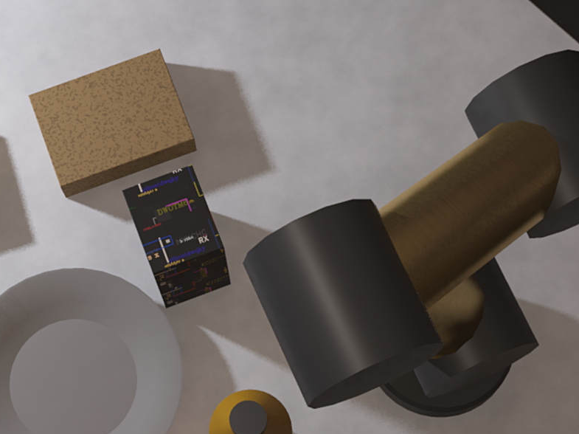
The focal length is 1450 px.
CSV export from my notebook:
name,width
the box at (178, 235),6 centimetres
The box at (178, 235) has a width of 6 centimetres.
